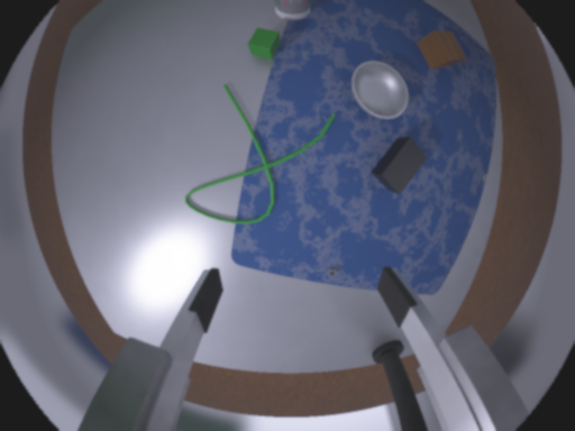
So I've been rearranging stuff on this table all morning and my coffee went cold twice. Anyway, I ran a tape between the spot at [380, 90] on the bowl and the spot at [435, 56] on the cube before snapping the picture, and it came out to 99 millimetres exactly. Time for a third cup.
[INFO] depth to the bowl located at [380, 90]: 162 millimetres
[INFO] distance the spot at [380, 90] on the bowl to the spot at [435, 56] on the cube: 99 millimetres
